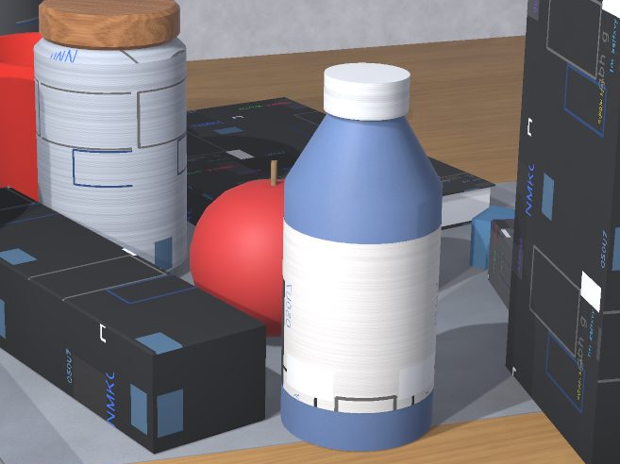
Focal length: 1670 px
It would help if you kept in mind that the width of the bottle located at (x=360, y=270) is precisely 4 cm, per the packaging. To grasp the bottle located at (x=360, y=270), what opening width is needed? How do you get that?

Physical size = 4.0 cm (as stated)
So the width is 4.0 cm.
